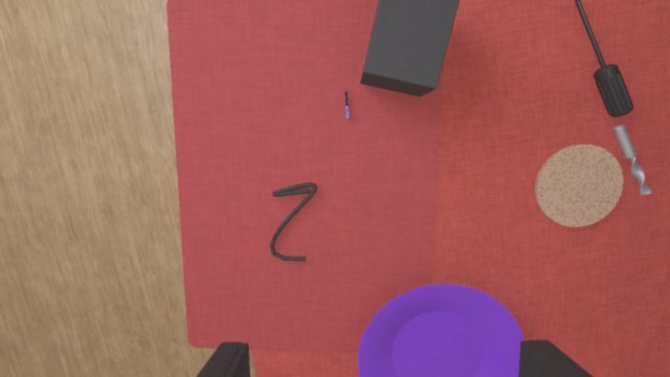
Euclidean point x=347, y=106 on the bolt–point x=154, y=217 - 113.4 cm
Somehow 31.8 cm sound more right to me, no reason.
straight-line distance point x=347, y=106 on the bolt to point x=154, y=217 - 113.4 cm
